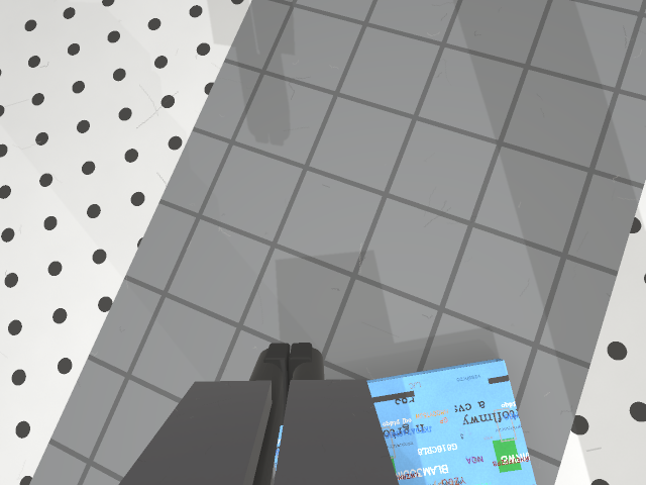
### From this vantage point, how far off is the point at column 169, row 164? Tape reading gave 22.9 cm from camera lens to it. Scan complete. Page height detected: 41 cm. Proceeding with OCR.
22.9 cm

